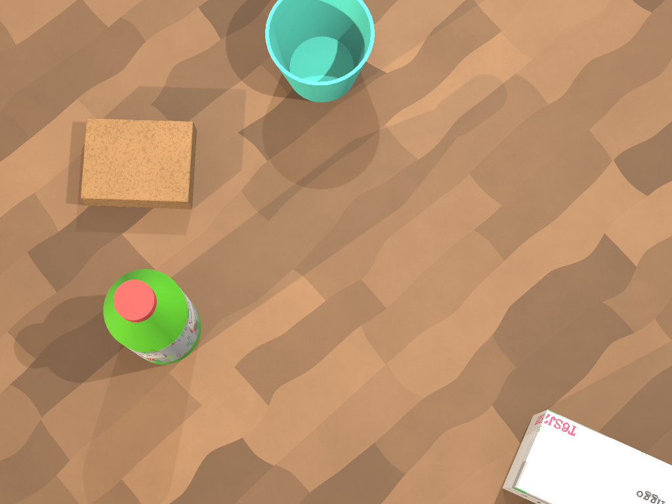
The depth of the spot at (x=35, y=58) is 113.7 cm.
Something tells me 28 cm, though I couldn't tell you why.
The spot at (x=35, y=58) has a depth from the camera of 113.7 cm.
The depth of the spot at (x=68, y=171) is 111.8 cm.
